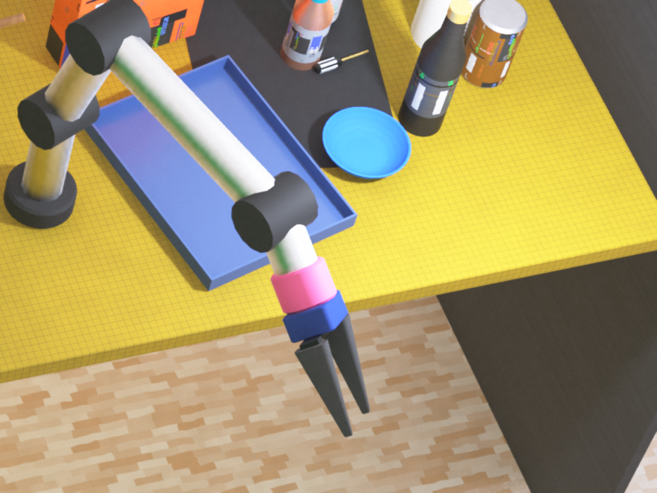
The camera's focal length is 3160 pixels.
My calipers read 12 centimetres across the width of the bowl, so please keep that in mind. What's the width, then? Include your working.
Actual span = 12.0 cm (your figure)
Answer: 12.0 cm
